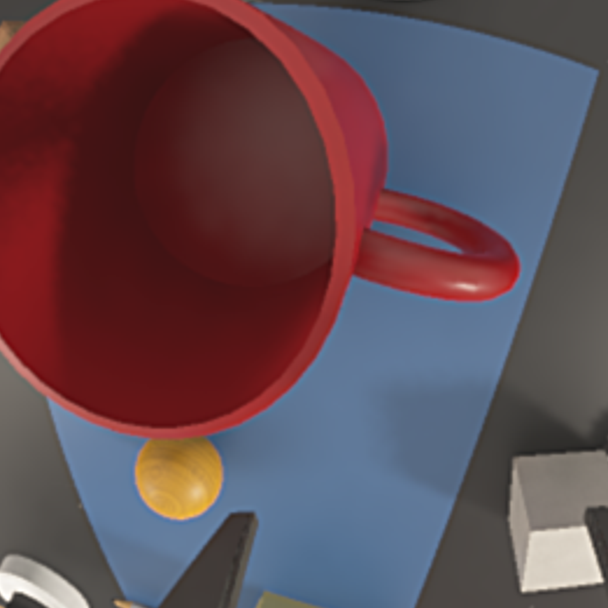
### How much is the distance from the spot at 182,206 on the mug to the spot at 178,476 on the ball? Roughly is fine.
10 centimeters.

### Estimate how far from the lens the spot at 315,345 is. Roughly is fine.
9 centimeters.

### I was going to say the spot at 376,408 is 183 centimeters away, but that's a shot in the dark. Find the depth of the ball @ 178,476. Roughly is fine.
18 centimeters.

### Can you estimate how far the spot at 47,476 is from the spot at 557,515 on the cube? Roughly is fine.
28 centimeters.

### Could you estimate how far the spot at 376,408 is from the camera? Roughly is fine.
19 centimeters.

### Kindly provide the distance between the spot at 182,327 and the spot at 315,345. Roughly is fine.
7 centimeters.

